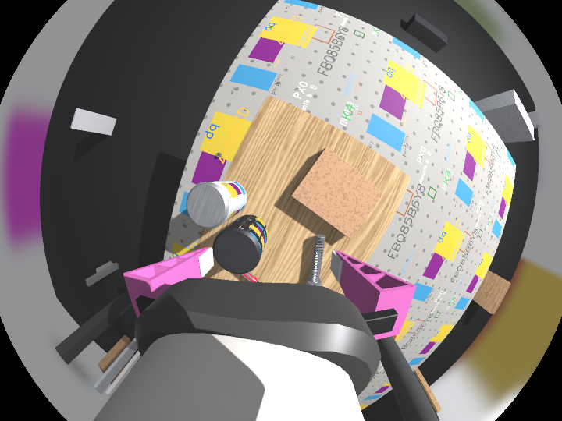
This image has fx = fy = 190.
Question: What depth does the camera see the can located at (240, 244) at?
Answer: Roughly 25.8 cm.

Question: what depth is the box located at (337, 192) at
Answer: Roughly 32.1 cm.

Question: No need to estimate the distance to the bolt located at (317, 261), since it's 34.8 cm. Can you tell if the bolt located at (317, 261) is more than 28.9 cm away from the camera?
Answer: Yes.

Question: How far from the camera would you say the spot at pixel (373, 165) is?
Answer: Roughly 33.8 cm.

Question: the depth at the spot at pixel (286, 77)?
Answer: Roughly 31.5 cm.

